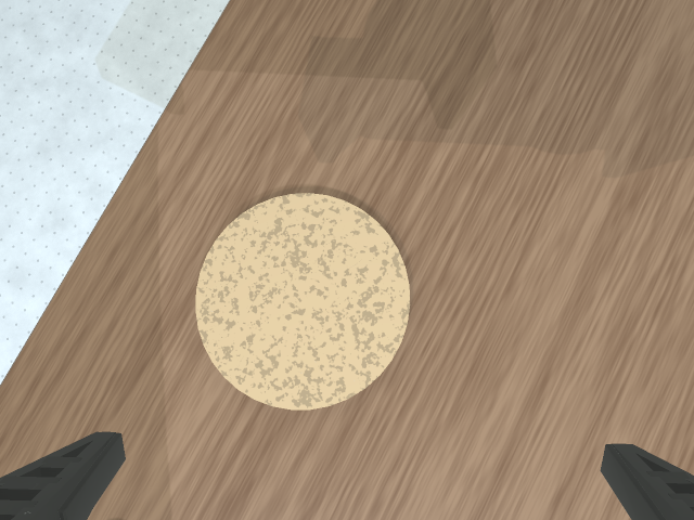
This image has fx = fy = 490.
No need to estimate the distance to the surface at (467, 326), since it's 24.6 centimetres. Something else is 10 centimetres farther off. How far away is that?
34.6 centimetres
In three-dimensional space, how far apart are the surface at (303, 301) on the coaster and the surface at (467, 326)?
8.4 centimetres
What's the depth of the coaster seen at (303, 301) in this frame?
25.1 centimetres
